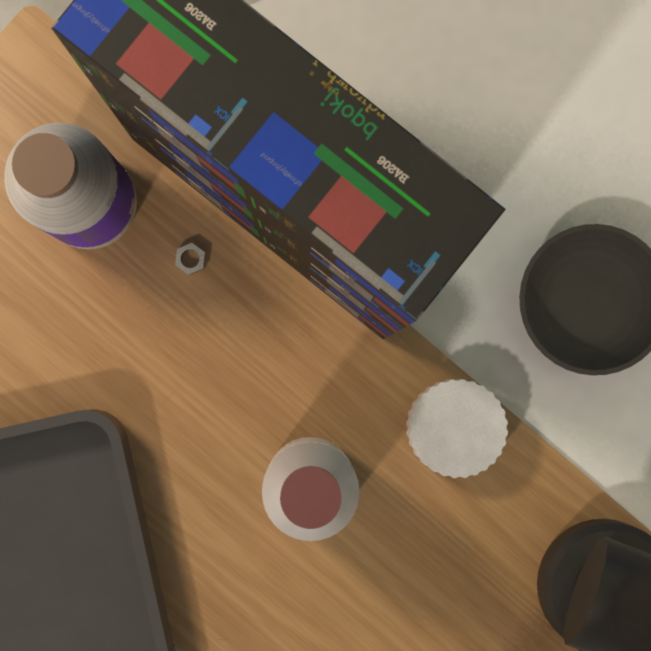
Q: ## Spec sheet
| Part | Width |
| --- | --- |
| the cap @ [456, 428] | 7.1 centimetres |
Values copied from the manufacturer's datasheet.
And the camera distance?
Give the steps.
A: Real size = 7.1 cm (as stated)
Edges: (408, 428), (506, 428)
Size in the image = 506 - 408 = 98 px
Focal length ≈ 1670 px
Depth = focal length * real size / size in the image = 1670 * 7.1 / 98 = 121.0 cm
